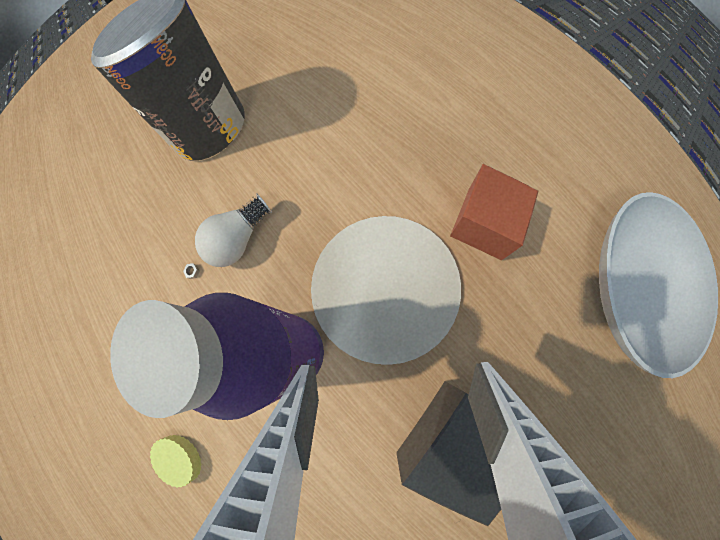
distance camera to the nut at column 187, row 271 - 8.4 inches
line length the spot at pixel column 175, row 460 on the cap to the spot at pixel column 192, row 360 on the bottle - 6.8 inches
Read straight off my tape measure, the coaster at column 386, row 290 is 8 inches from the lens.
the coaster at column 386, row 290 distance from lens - 8 inches
